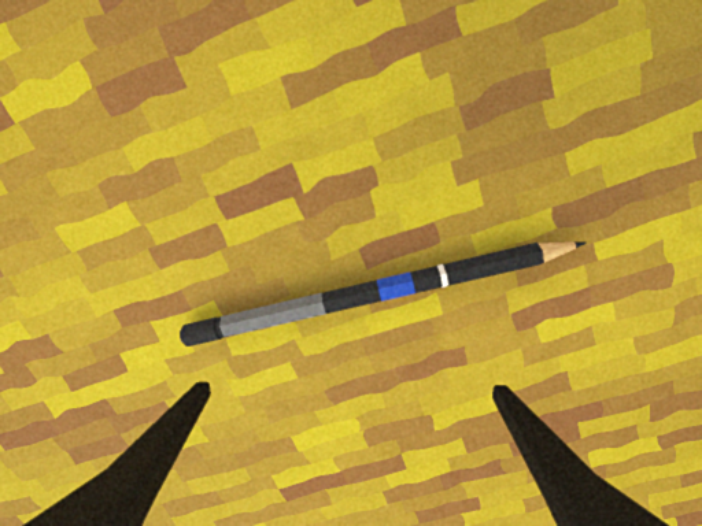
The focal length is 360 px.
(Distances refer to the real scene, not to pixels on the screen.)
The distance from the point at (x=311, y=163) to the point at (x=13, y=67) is 9.8 centimeters.
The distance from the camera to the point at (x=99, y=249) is 13.3 centimeters.
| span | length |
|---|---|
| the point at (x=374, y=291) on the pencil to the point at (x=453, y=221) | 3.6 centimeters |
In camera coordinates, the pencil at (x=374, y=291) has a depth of 12.4 centimeters.
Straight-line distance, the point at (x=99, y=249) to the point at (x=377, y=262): 9.9 centimeters.
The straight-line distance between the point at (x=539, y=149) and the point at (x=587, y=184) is 2.1 centimeters.
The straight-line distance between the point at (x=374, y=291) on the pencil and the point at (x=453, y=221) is 3.6 centimeters.
